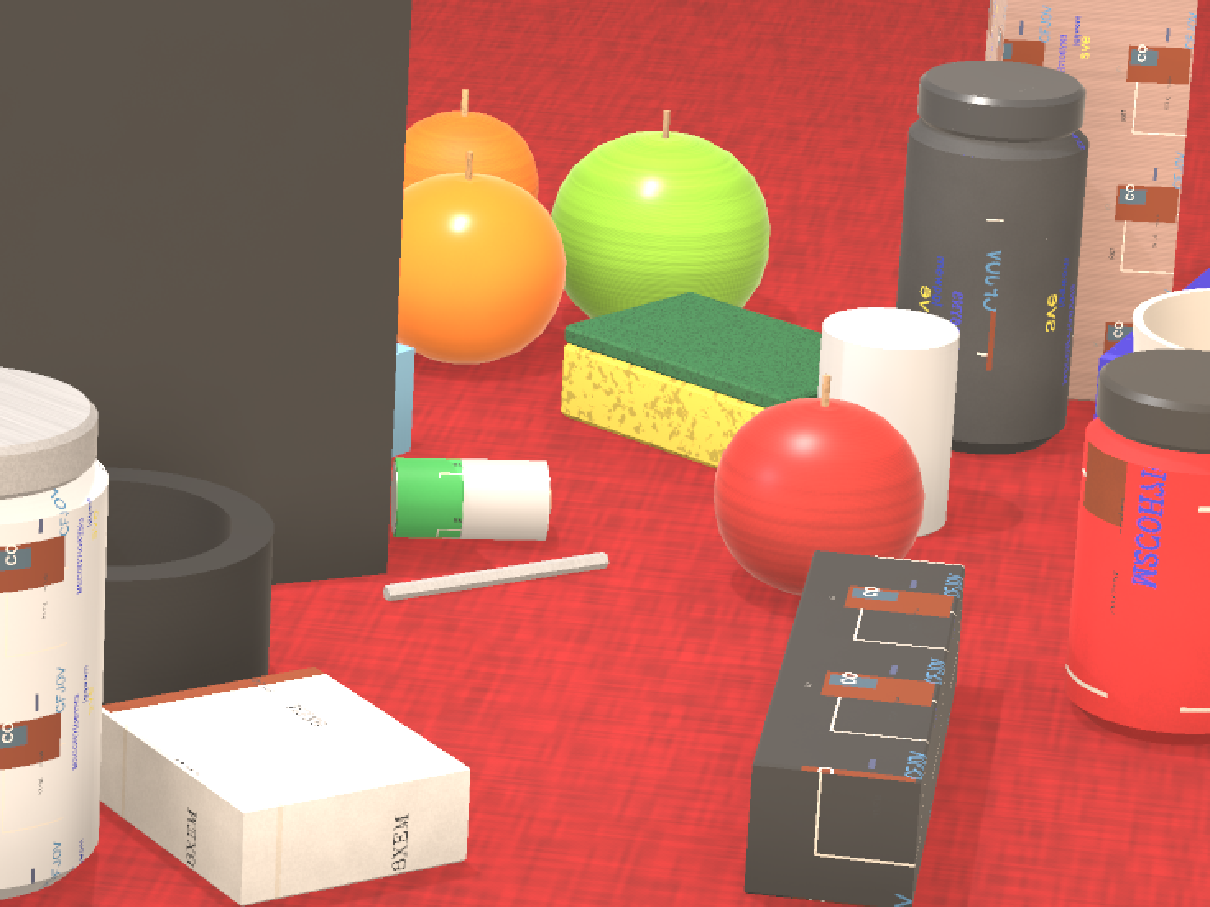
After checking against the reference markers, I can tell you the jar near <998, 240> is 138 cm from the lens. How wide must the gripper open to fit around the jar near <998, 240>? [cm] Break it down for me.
Depth = 138.0 cm (given)
Edges: (901, 251), (1077, 263)
Apparent size = sqrt((1077 - 901)^2 + (263 - 251)^2) = 176 px
Focal length: about 5170 px
Physical size = depth * apparent size / focal length = 138.0 * 176 / 5170 = 4.7 cm
